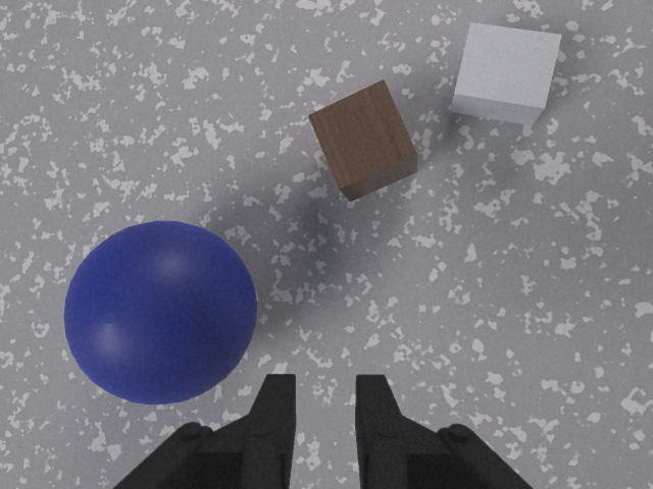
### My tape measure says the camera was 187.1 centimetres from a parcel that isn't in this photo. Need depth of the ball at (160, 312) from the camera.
14.5 centimetres, roughly.

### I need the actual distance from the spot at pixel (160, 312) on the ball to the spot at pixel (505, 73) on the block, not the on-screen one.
That's roughly 14.5 centimetres.

